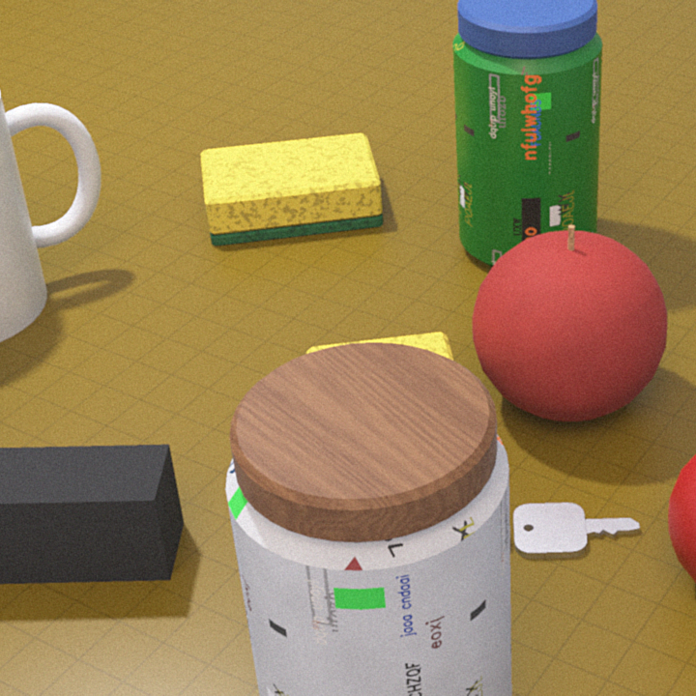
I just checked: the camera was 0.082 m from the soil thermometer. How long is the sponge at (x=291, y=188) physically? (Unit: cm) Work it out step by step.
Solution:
Depth ≈ 70.1 cm
Opposite edges: (205, 198), (378, 178)
Size in pixels = √((378 - 205)² + (198 - 178)²) = 174 px
Focal length ≈ 1440 px
Actual size = depth · size in pixels / focal length = 70.1 · 174 / 1440 = 8.5 cm
